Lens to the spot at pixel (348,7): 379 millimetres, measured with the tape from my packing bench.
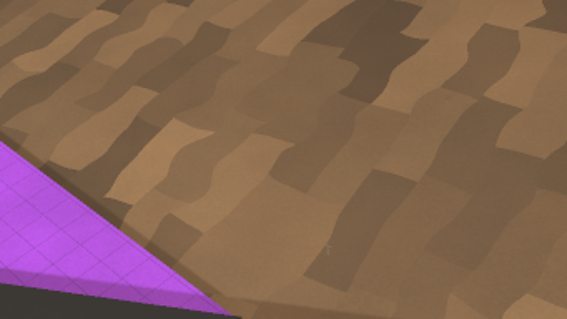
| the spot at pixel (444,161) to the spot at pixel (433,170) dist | 6 millimetres |
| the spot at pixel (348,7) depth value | 379 millimetres |
